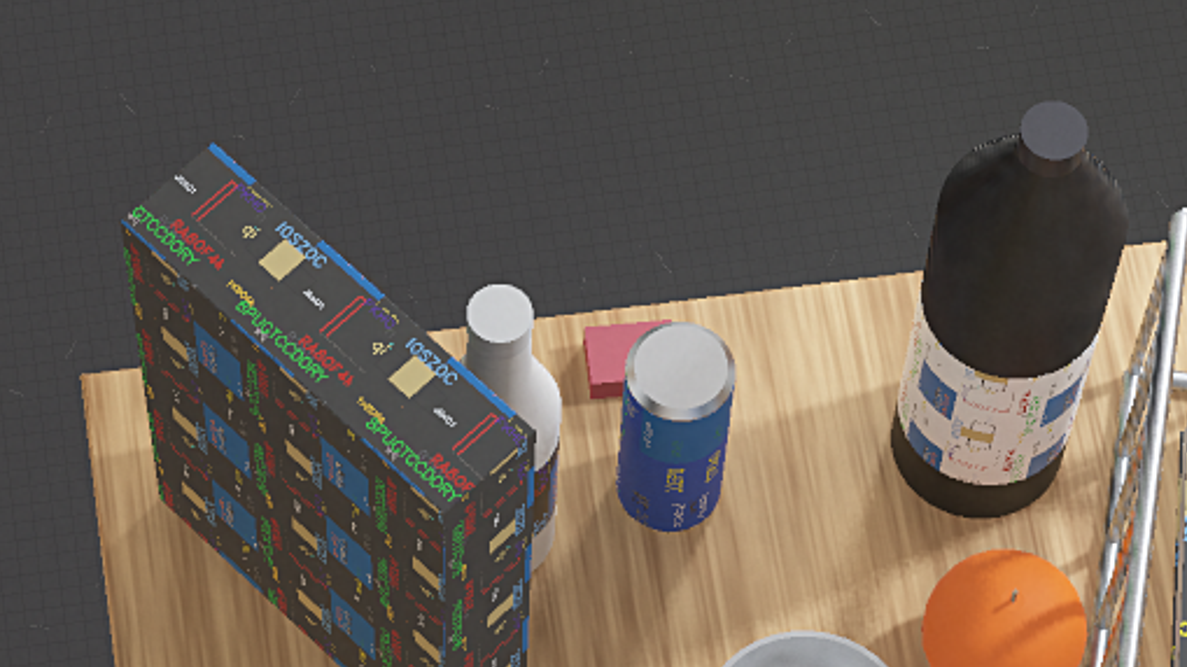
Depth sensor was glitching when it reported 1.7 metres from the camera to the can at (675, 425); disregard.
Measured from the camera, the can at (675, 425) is 2.09 metres away.
